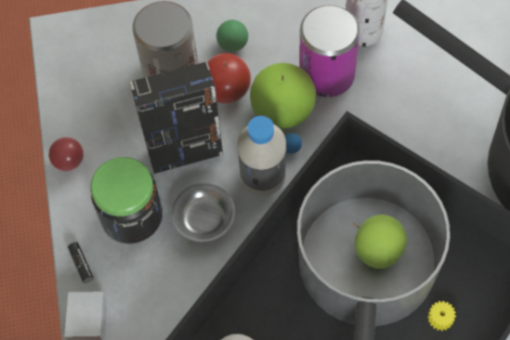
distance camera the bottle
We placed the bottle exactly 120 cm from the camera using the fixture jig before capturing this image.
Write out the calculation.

Distance ≈ 120.0 cm (your figure)
No estimate is needed, so the answer is 120.0 cm.
